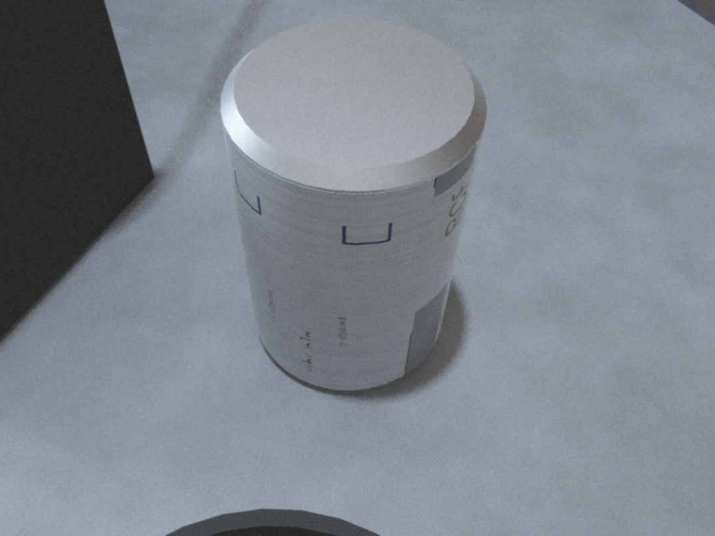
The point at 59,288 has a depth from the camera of 27.8 cm.
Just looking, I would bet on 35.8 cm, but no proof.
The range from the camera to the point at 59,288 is 27.8 cm.
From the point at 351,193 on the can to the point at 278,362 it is 10.4 cm.
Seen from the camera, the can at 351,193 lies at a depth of 16.9 cm.
